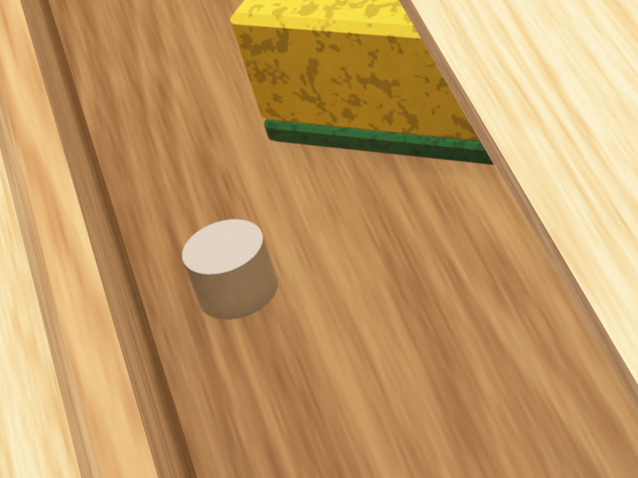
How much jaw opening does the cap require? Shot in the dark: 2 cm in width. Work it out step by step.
Distance ≈ 50.1 cm
Edges: (191, 283), (269, 255)
Size in the image = √((269 − 191)² + (283 − 255)²) = 83 px
Focal length ≈ 2220 px
Physical size = distance × size in the image ÷ focal length = 50.1 × 83 ÷ 2220 = 1.9 cm
